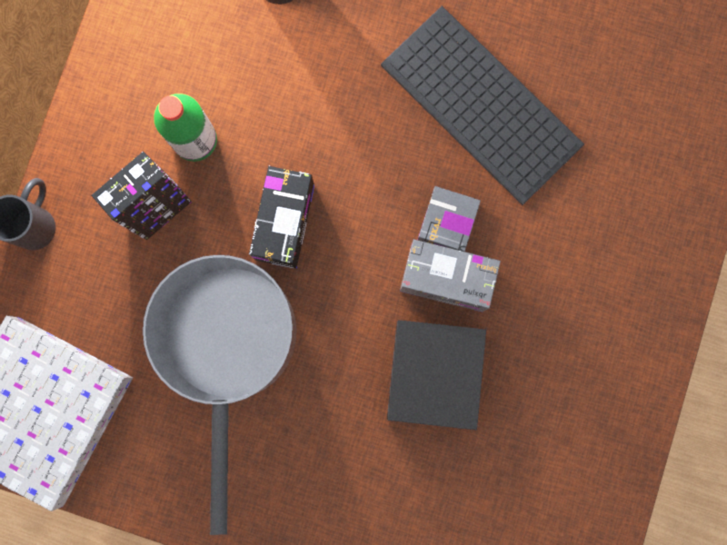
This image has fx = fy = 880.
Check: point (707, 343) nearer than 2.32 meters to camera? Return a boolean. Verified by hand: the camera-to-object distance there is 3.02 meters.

false

